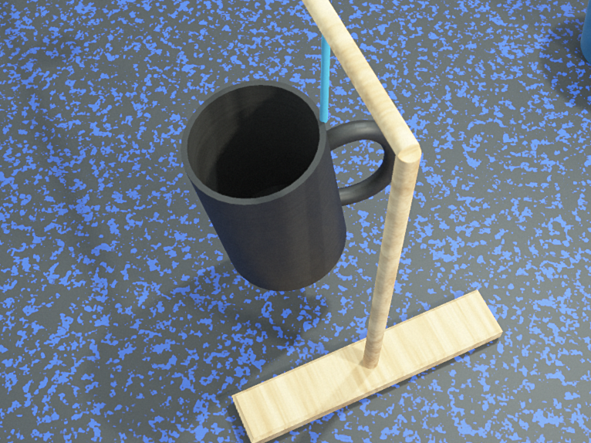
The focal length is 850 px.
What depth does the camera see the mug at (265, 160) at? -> Looks like 46.8 cm.
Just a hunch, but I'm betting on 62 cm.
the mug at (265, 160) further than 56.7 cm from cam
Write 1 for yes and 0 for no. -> 0
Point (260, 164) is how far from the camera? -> About 47.1 cm.
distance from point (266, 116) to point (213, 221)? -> ~6 cm
